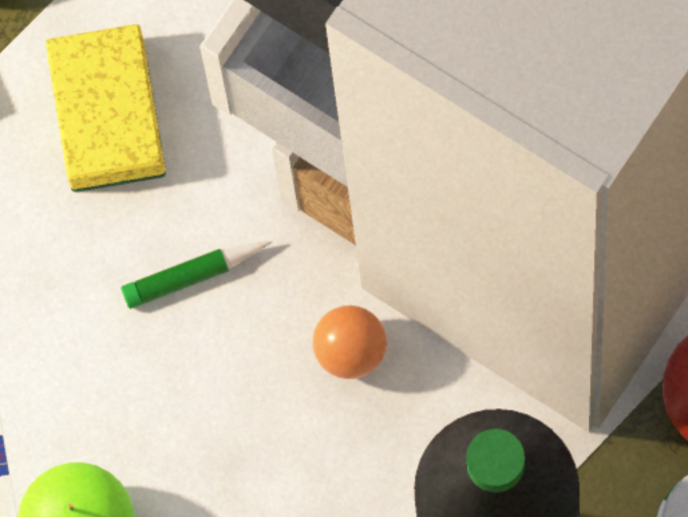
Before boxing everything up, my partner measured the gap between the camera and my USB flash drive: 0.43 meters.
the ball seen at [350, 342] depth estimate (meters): 3.04
